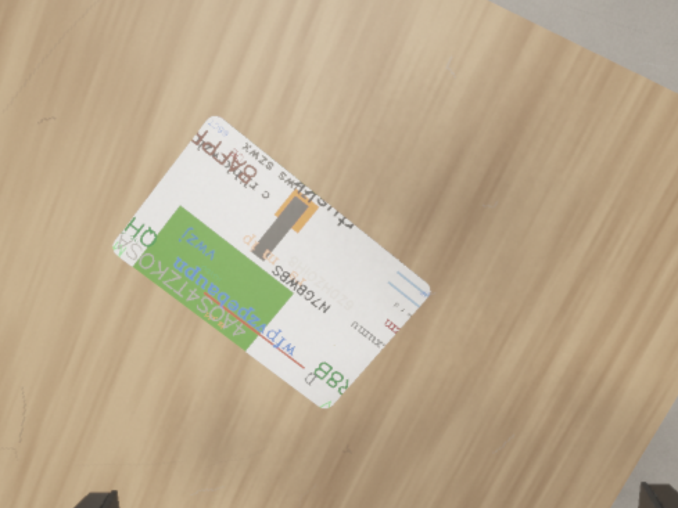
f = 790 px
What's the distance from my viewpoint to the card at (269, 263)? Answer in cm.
~24.5 cm

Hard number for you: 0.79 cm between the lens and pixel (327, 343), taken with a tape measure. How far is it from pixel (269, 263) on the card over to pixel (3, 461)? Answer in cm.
~11.4 cm

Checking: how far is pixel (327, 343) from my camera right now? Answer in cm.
0.79 cm can't be right. It looks like about 25.1 cm.

